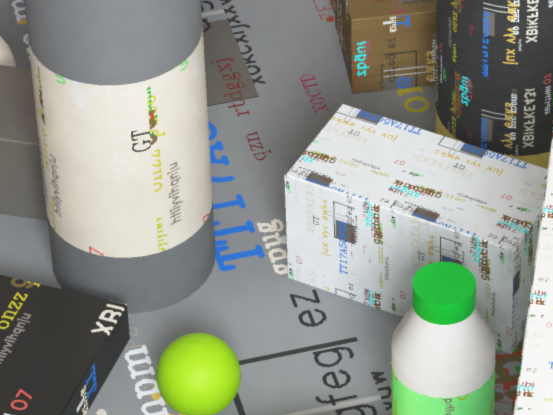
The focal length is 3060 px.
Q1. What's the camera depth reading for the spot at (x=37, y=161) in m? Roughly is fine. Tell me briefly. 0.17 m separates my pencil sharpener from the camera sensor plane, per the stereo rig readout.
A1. The depth is 1.6 m.

